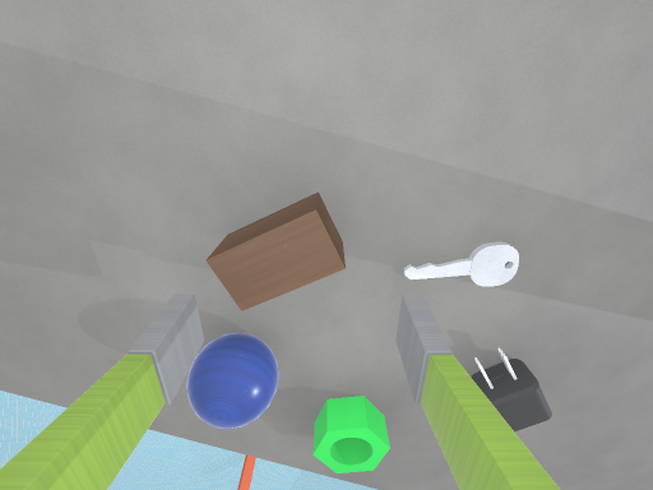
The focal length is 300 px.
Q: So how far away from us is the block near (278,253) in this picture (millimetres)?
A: 113 millimetres
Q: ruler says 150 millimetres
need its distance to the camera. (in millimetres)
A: 150 millimetres
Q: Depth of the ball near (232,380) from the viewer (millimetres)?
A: 169 millimetres
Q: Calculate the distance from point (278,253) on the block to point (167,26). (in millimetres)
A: 121 millimetres
